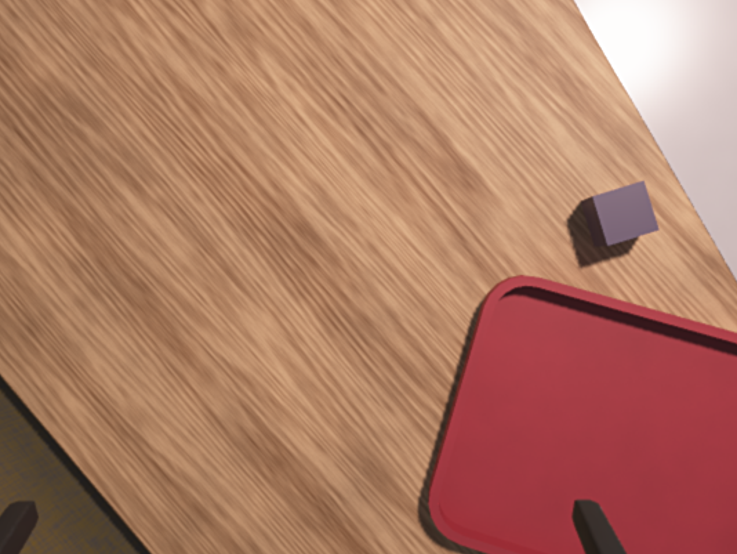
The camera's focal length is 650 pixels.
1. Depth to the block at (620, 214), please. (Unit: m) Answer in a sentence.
It's 0.32 m away.
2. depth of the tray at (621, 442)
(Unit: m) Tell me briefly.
About 0.343 m.
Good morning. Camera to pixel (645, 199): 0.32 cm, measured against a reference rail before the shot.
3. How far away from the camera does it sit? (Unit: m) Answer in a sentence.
Roughly 0.319 m. The 0.32 cm figure must have the wrong number or unit.
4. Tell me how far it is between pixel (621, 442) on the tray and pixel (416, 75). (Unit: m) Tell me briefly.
0.222 m or so.
